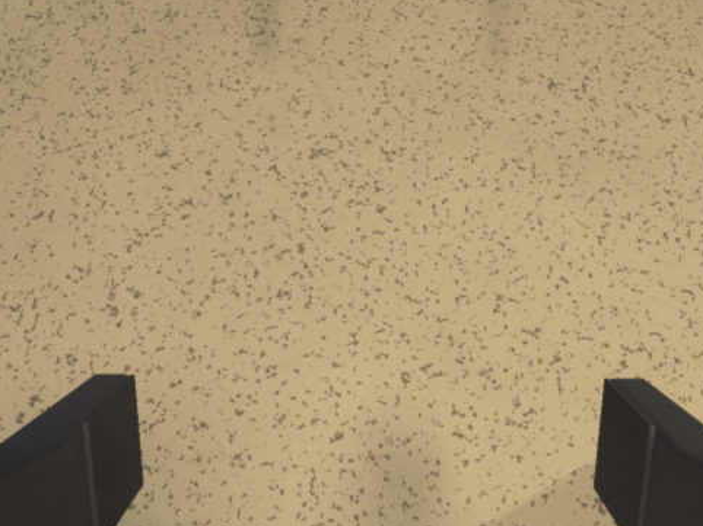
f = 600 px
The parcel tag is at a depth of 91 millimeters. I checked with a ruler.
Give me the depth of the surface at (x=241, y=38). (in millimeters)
311 millimeters
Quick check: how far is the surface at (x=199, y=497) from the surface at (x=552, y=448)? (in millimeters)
133 millimeters
